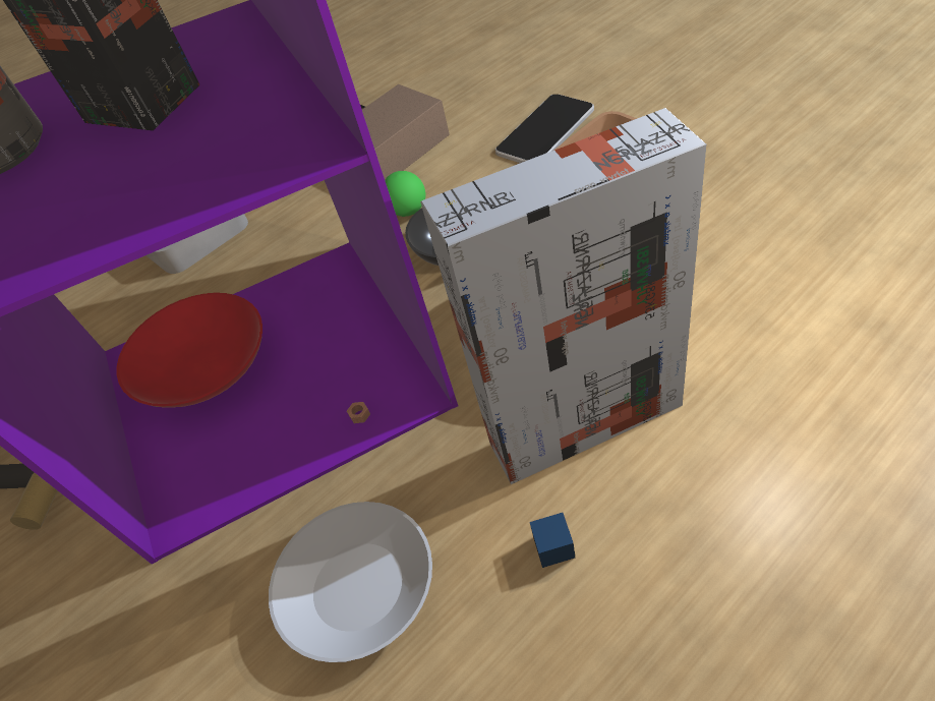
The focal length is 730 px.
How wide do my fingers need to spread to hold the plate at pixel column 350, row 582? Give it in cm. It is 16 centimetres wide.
16 centimetres
